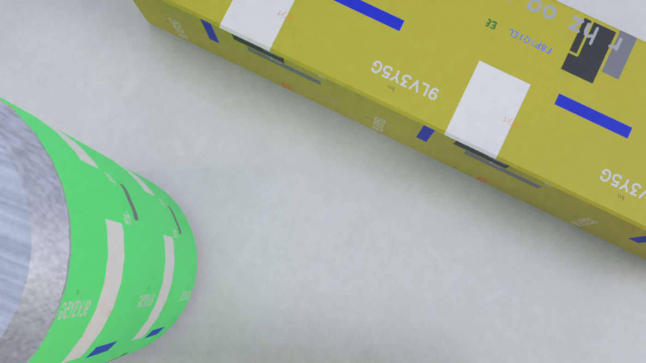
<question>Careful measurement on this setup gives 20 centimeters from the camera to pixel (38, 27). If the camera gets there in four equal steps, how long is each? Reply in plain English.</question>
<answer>It works out to 5 centimeters.</answer>
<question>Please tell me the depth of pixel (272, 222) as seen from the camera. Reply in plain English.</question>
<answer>19.5 centimeters.</answer>
